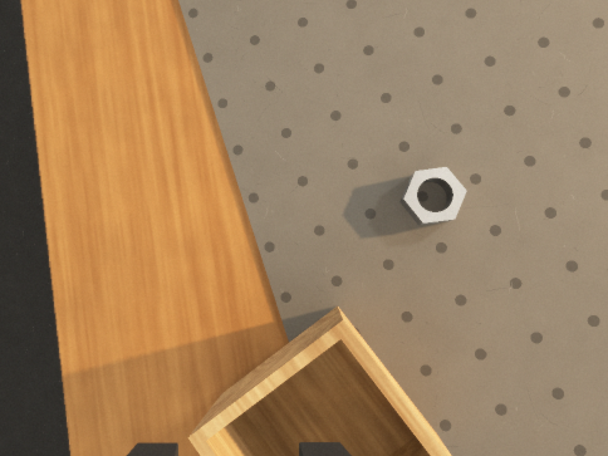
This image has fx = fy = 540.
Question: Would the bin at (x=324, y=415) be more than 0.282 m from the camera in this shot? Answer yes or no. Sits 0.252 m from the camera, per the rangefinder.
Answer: no

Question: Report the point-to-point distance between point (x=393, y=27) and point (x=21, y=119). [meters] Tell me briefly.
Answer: It comes to 0.875 m.

